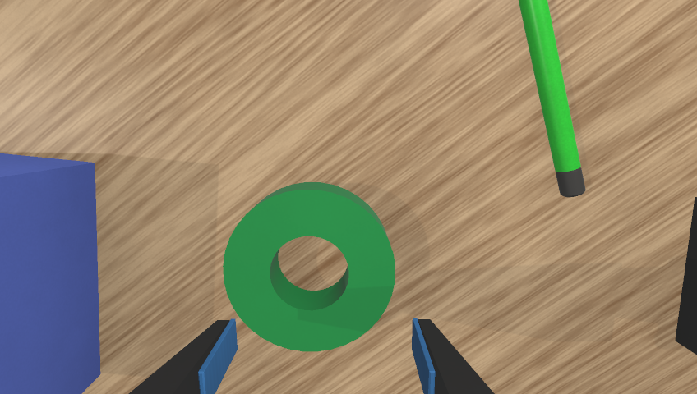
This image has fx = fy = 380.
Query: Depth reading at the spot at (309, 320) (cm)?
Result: 15.7
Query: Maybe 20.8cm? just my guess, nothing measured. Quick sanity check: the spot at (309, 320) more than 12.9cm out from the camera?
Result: yes
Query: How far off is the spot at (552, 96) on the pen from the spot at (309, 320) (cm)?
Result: 13.4
